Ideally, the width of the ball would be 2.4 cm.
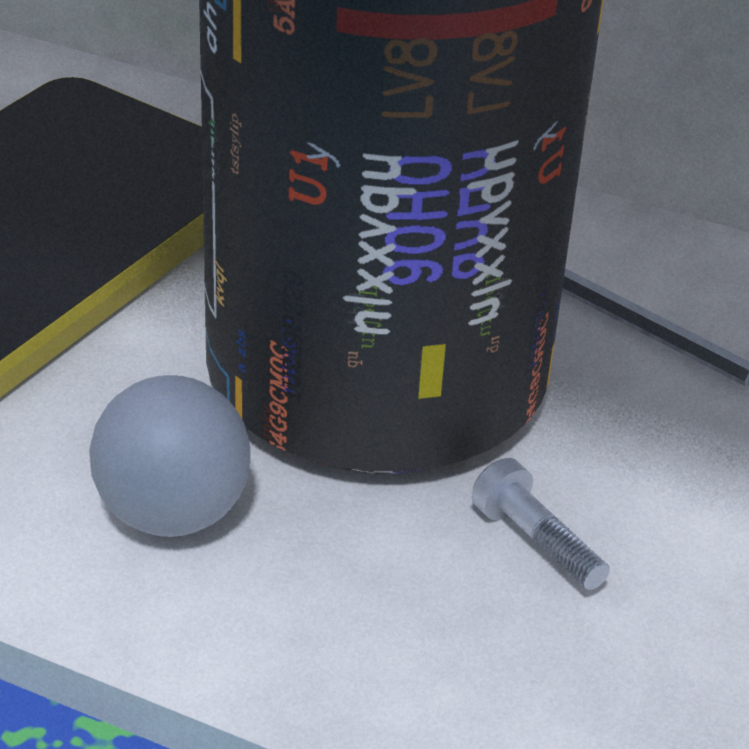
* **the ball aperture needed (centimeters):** 2.8
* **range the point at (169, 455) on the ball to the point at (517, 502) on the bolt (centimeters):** 6.5
